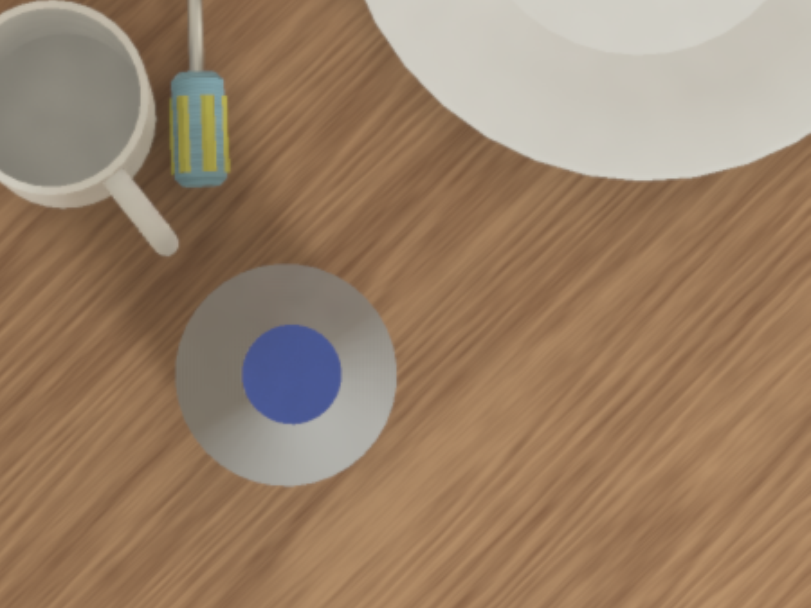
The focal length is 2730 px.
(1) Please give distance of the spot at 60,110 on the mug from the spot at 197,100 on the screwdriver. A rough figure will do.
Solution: about 6 cm
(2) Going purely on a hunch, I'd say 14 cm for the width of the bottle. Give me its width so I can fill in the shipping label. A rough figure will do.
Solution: about 7 cm
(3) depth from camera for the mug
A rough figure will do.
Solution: about 112 cm
